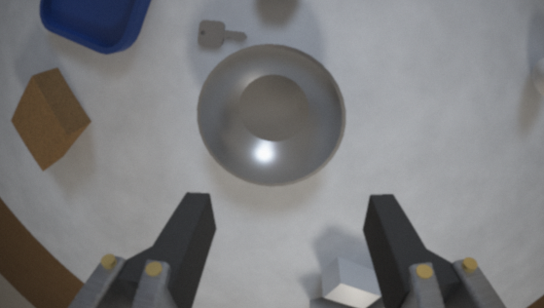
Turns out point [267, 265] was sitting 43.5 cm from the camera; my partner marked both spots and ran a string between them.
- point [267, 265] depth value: 43.5 cm
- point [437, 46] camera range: 26 cm
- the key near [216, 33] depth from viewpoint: 27.9 cm
